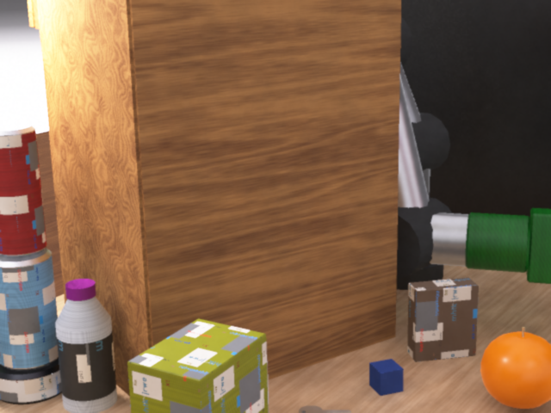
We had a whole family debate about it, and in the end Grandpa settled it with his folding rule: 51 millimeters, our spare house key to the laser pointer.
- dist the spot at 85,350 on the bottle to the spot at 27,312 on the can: 76 millimeters
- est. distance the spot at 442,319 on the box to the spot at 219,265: 274 millimeters
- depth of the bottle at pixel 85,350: 909 millimeters
